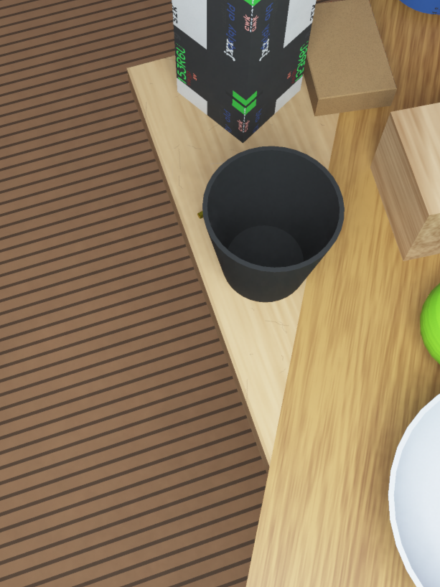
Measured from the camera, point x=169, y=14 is 1.577 m away.
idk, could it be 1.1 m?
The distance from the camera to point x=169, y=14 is 1.577 m.
